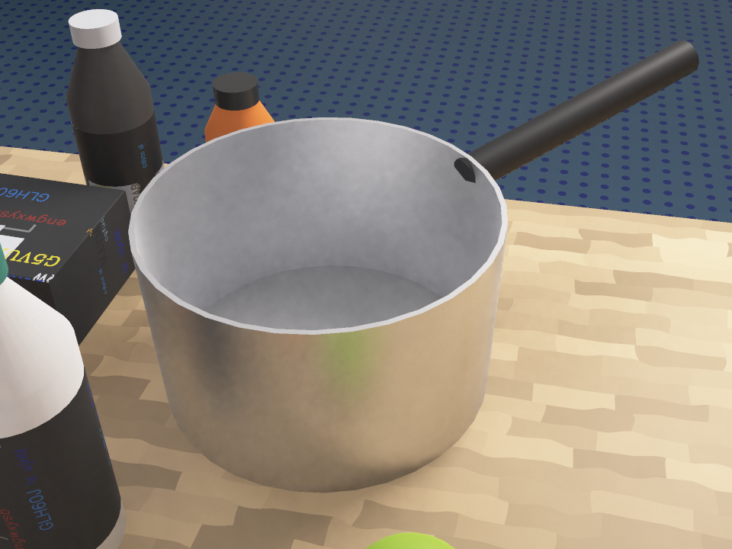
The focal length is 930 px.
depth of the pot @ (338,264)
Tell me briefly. 640 millimetres.
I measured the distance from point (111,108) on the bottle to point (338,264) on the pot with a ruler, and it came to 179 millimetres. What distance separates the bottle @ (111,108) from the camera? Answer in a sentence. It's 590 millimetres away.
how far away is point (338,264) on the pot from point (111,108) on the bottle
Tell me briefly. 179 millimetres
